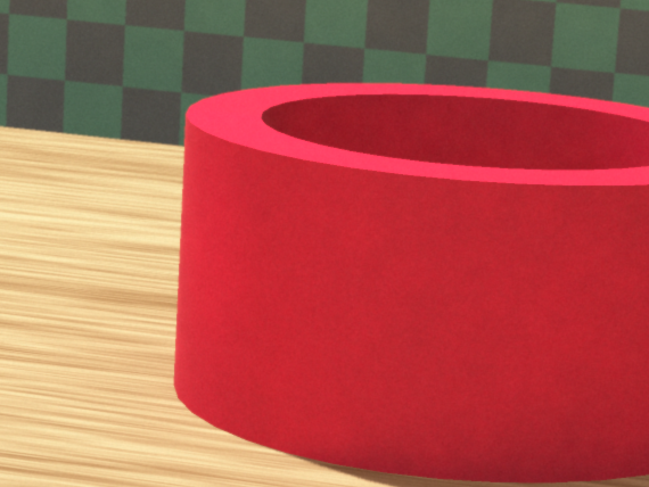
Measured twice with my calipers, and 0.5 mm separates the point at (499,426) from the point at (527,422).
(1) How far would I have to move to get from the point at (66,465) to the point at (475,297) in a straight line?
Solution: 6.9 cm
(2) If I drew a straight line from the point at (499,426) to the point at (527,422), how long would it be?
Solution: That 0.5 mm doesn't fit this picture. I'd estimate 0.5 cm.
